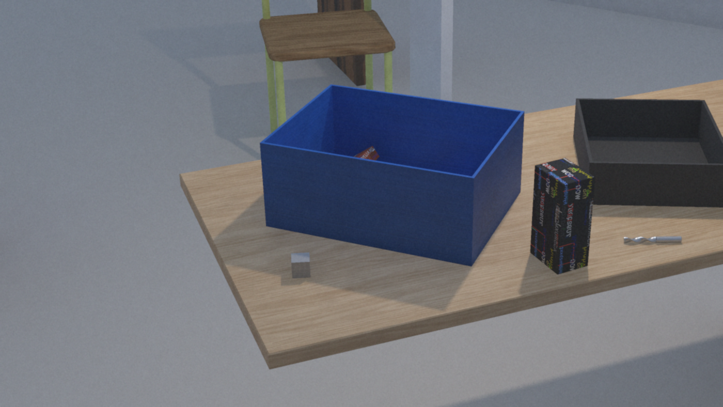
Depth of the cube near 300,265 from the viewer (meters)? 1.84 m
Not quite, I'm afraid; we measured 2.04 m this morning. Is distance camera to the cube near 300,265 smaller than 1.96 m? no
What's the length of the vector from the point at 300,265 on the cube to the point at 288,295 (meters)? 0.07 m
